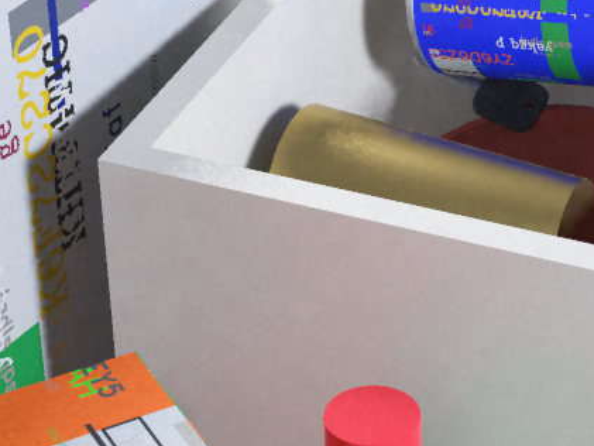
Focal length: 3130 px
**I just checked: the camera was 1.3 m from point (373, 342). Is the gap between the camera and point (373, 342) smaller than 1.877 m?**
Yes.

